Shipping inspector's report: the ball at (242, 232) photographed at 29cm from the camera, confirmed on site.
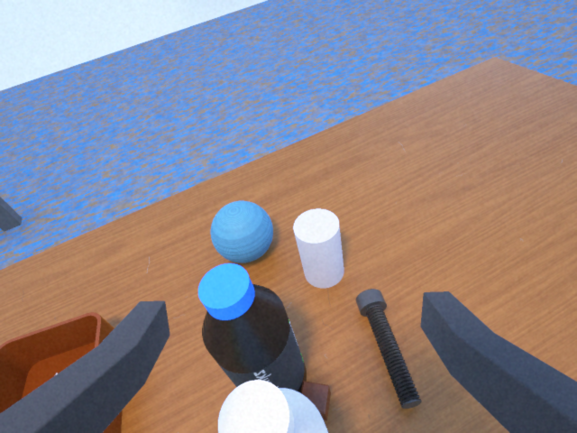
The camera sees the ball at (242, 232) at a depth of 29cm.
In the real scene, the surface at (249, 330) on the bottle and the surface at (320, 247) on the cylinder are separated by 10cm, point to point.
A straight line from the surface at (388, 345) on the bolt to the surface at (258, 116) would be 192cm long.
